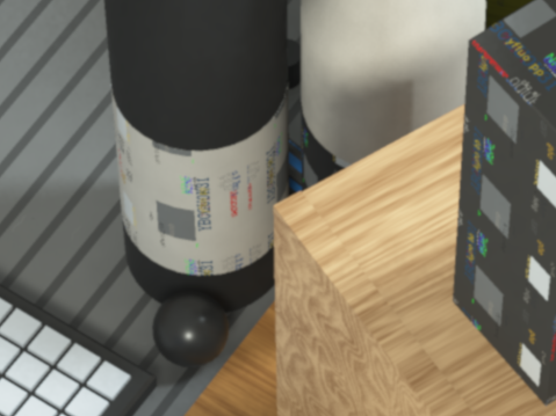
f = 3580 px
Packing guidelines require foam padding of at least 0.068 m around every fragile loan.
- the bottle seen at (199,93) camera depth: 1.7 m.
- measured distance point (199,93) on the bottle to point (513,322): 0.3 m.
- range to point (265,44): 1.7 m.
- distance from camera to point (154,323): 1.8 m.
